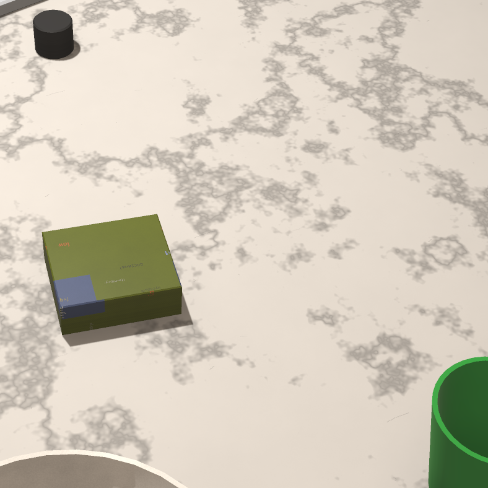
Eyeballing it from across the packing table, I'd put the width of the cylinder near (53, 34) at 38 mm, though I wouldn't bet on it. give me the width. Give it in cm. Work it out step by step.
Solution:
Depth ≈ 95.9 cm
Edge pixels: (34, 35), (72, 33)
Apparent size = √((72 − 34)² + (35 − 33)²) = 38 px
Focal length ≈ 1150 px
Actual size = depth × apparent size / focal length = 95.9 × 38 / 1150 = 3.2 cm
